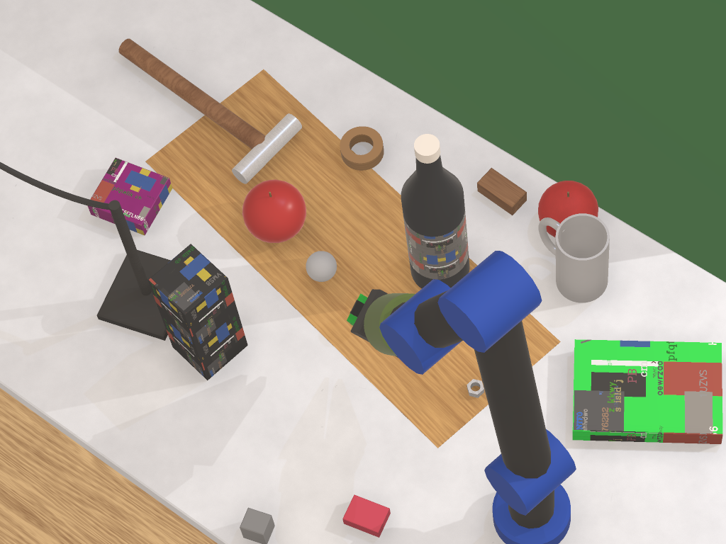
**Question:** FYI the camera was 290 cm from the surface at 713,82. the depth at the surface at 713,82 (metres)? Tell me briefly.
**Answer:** 2.9 m, going by the figure you gave.

